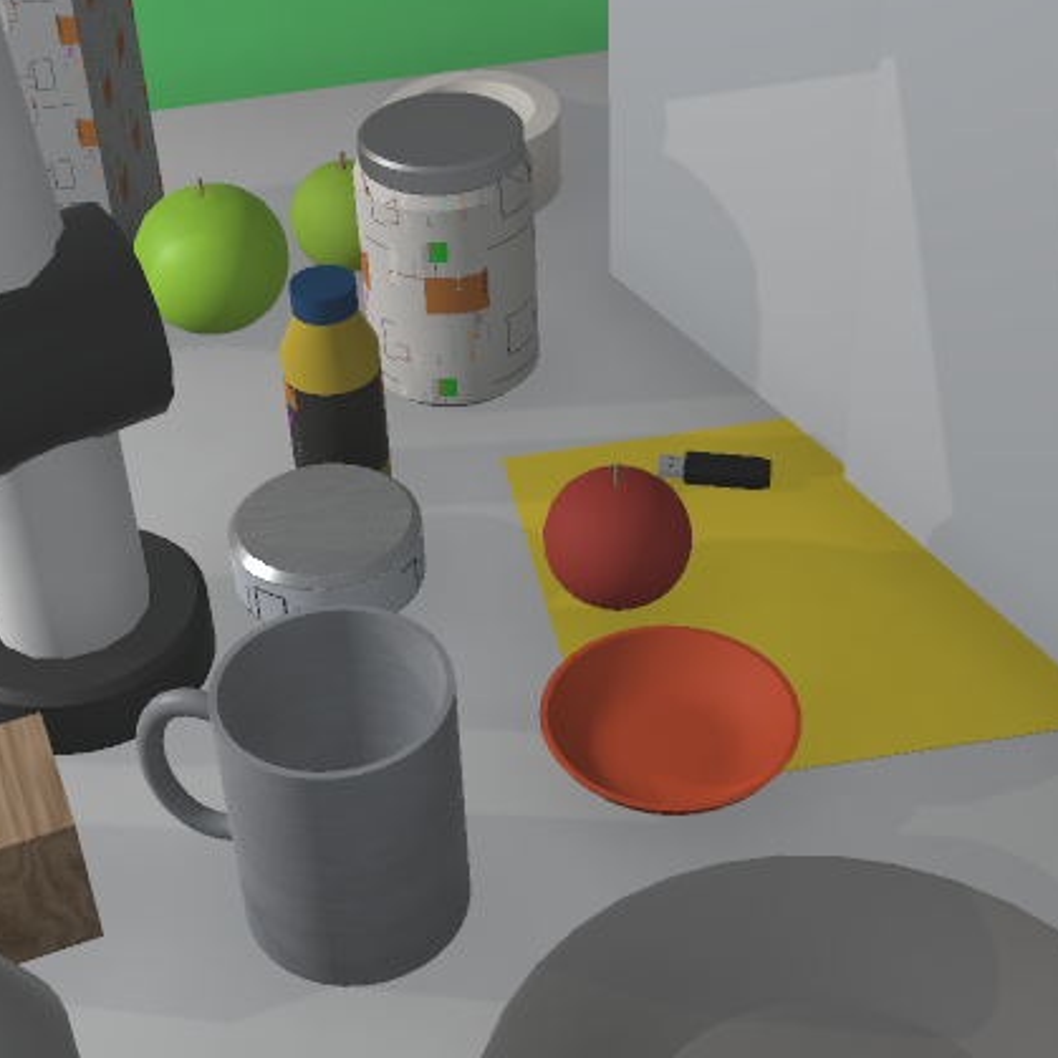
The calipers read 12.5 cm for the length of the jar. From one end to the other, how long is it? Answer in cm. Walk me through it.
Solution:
Real size: about 12.5 cm, as given
Answer: 12.5 cm
